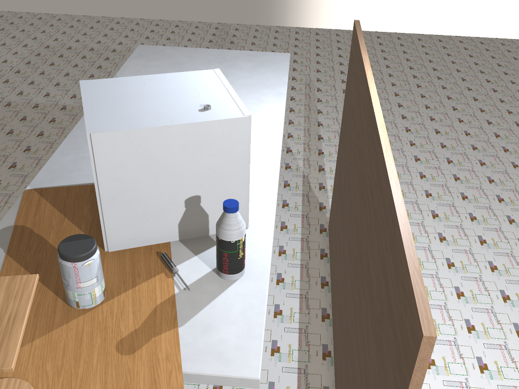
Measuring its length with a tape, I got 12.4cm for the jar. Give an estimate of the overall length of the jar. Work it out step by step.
Actual size = 12.4 cm, as given
Answer: 12.4 cm
